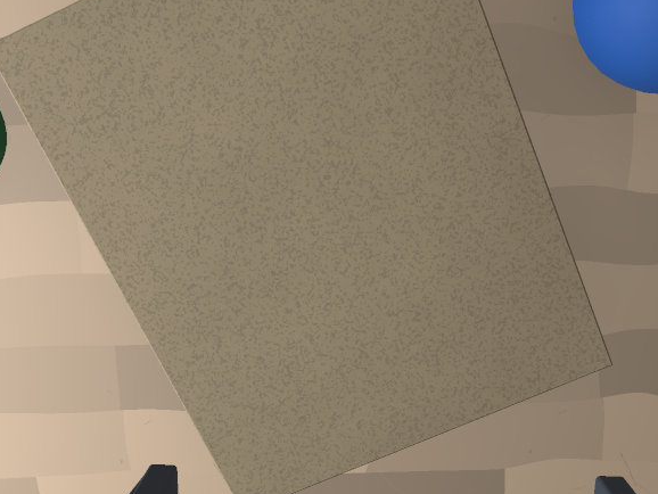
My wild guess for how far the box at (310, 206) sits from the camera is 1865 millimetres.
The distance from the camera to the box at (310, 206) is 192 millimetres.
